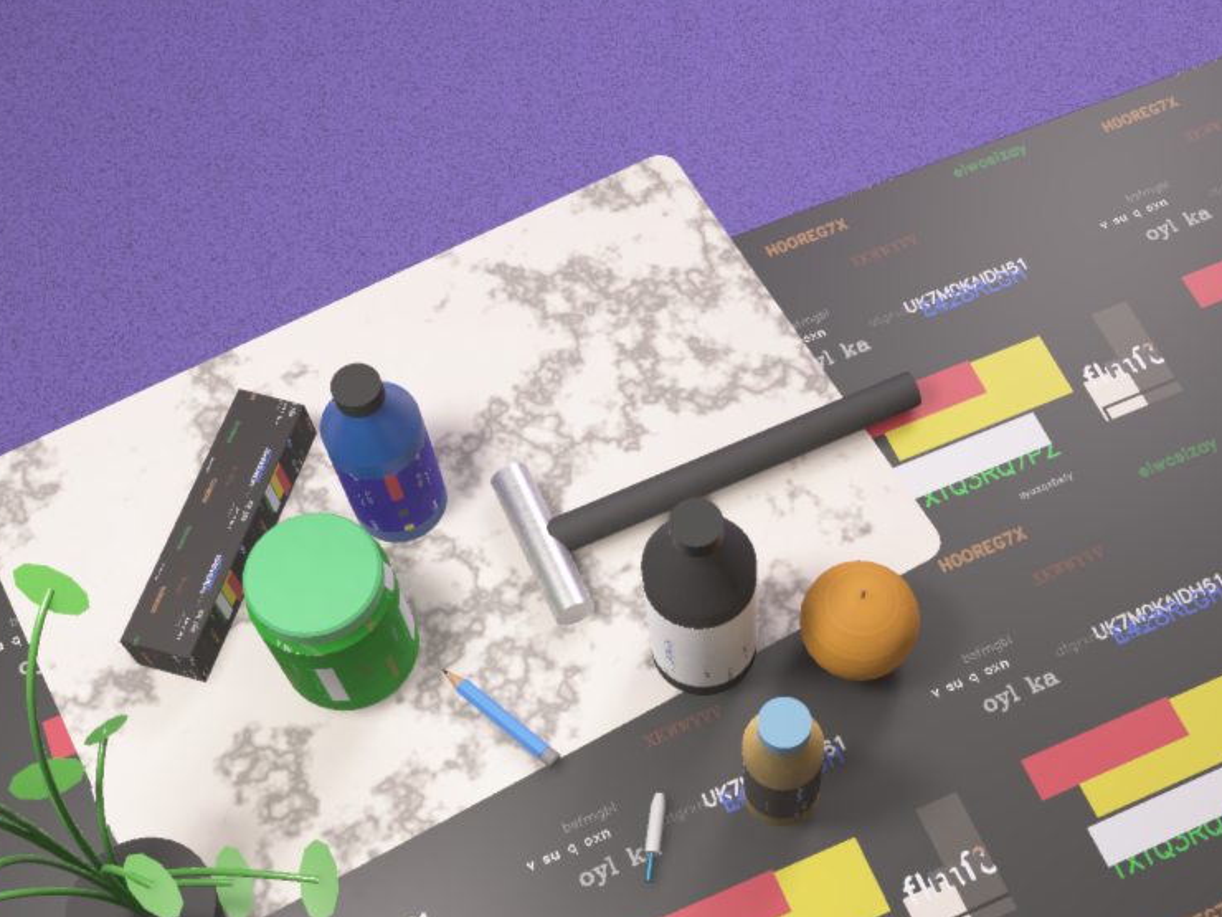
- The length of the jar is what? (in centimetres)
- I'd say 12.8 cm.
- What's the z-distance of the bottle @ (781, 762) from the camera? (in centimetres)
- Maybe 97.2 cm.
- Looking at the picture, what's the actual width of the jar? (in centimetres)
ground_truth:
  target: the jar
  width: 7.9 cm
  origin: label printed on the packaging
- 7.9 cm wide.
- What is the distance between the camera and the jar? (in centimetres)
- 95.3 cm from the camera.
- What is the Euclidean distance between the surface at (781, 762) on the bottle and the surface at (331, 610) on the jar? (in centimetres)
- Straight line: 26 cm.
